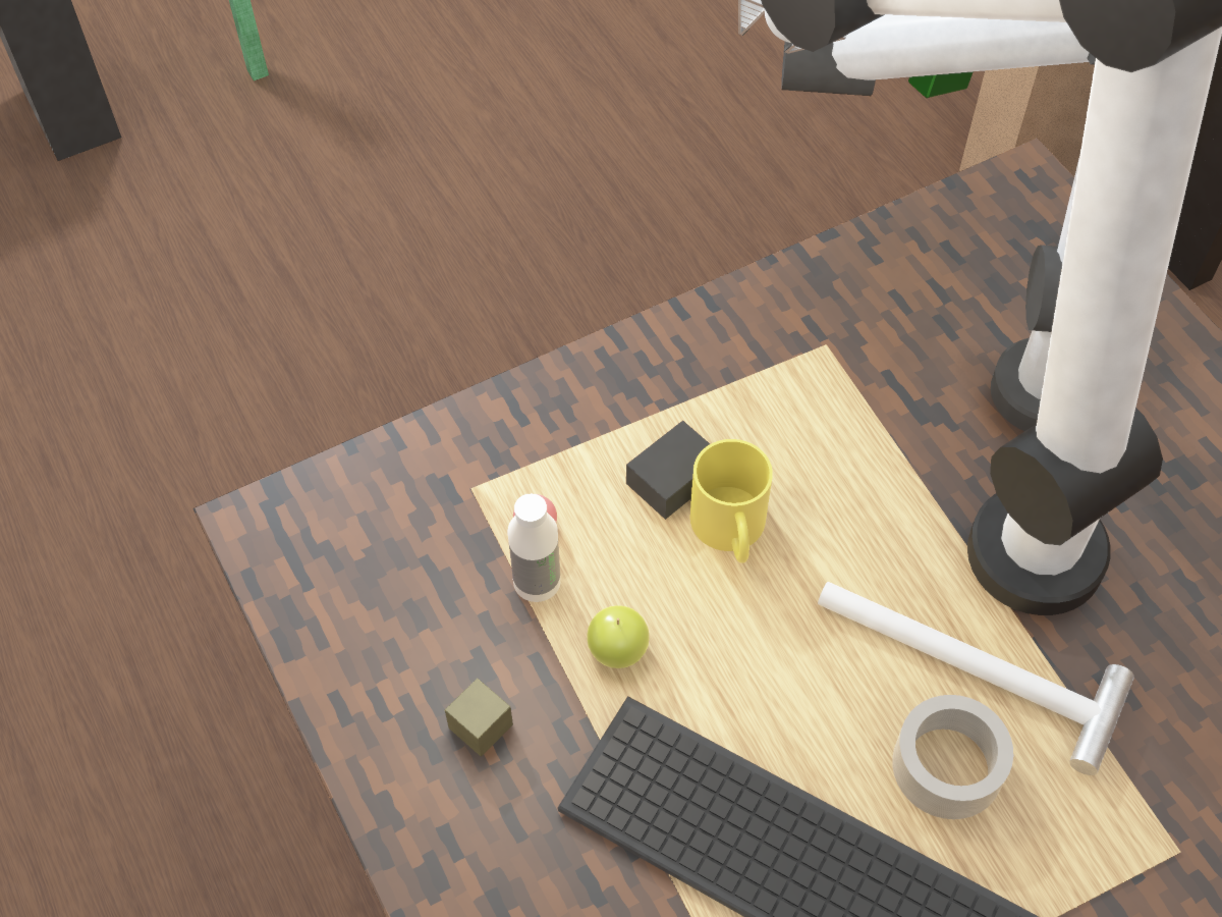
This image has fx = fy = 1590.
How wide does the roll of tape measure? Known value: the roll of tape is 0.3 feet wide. 0.3 feet
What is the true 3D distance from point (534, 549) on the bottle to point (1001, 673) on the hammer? about 1.4 feet
